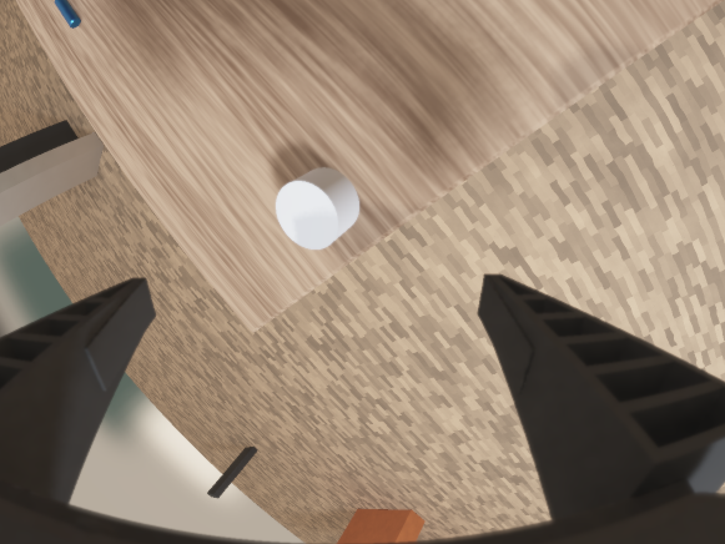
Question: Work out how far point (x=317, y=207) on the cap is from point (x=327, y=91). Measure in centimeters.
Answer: 4.6

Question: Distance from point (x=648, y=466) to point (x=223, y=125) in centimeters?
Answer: 19.3

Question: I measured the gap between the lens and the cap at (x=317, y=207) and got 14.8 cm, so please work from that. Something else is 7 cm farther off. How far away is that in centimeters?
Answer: 21.8

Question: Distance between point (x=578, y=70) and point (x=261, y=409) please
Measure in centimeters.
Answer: 262

